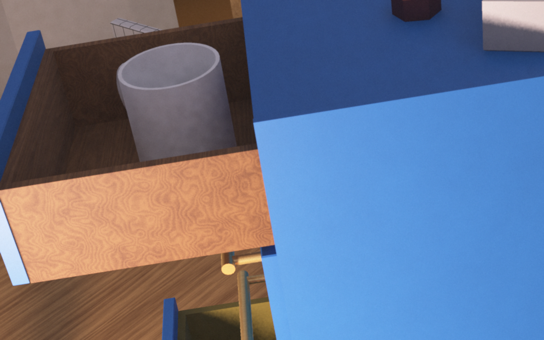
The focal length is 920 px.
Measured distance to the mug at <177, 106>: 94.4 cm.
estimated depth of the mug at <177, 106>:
94.4 cm
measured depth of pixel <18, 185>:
84 cm
